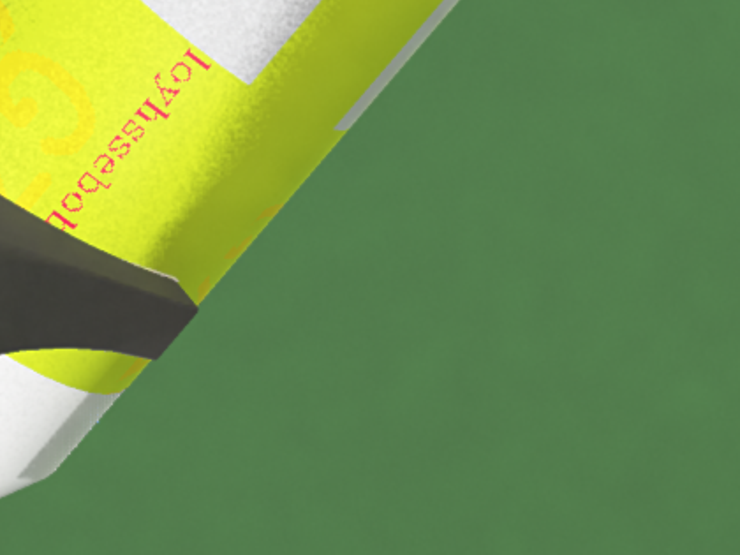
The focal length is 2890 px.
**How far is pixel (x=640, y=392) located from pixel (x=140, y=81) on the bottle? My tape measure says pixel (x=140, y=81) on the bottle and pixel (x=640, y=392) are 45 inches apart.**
45 inches.

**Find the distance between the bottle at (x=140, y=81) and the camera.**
About 14.9 inches.

